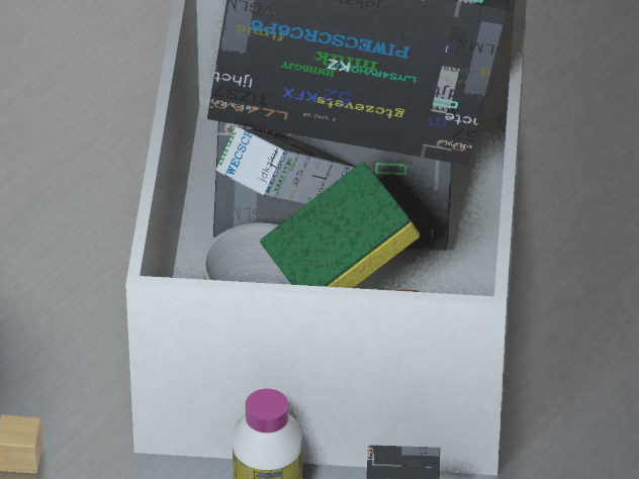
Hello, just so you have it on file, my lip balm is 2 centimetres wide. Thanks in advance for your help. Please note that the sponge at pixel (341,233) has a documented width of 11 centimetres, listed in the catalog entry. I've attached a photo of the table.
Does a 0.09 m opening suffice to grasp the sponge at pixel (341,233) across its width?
no
